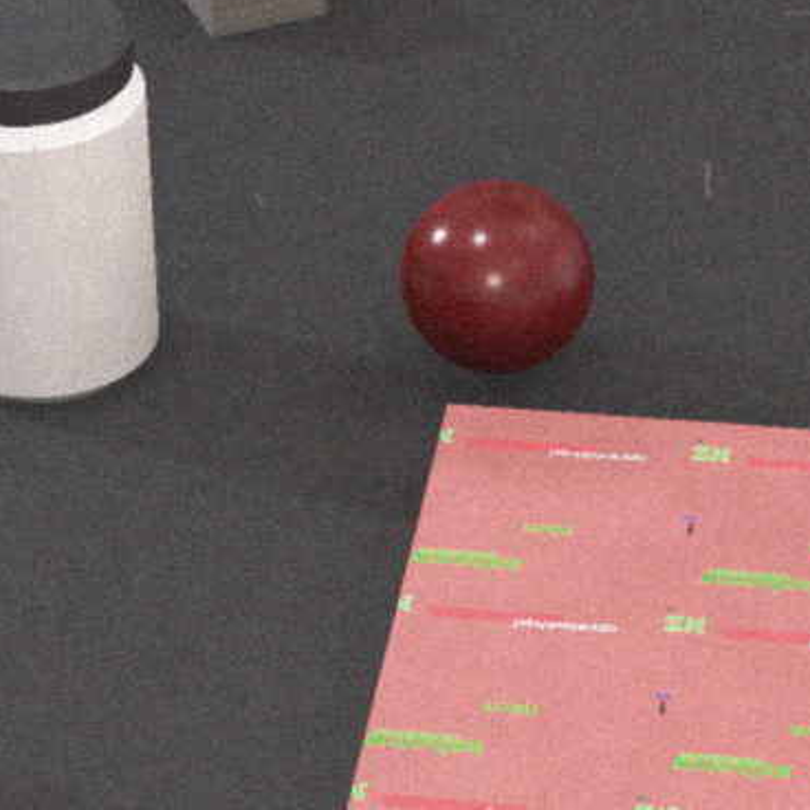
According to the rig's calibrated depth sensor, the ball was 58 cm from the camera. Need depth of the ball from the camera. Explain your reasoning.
Depth: about 58.0 cm (given)
There's nothing to calculate: the depth is 58.0 cm.
